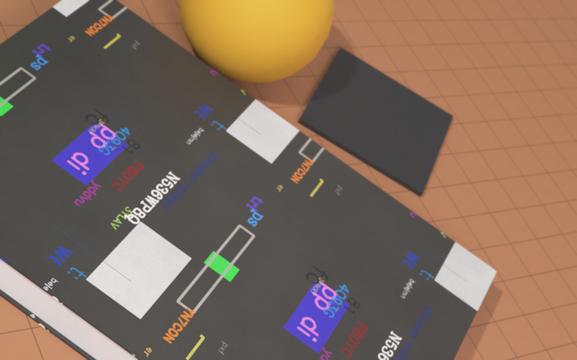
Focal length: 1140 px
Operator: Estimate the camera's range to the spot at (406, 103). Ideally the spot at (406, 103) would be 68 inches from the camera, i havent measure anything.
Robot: about 20.9 inches
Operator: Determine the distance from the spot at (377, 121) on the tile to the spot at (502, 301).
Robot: about 3.9 inches
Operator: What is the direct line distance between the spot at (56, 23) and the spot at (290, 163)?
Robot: about 4.2 inches
